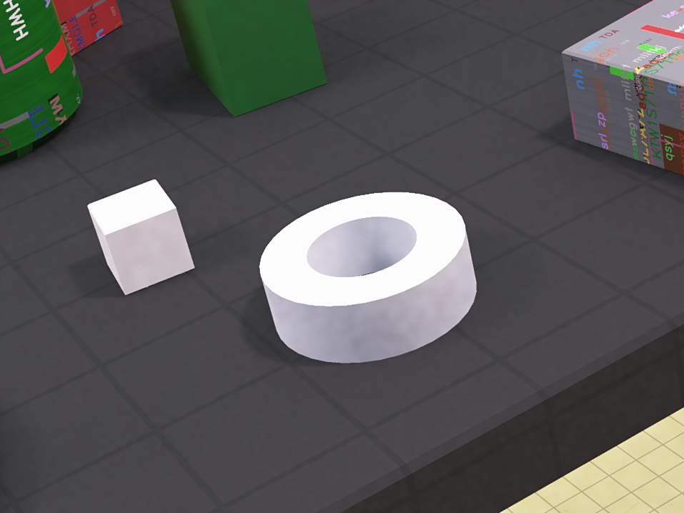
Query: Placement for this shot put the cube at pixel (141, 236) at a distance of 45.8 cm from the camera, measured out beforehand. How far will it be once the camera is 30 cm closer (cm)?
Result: 15.8 cm
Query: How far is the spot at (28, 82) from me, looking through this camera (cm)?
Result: 56 cm
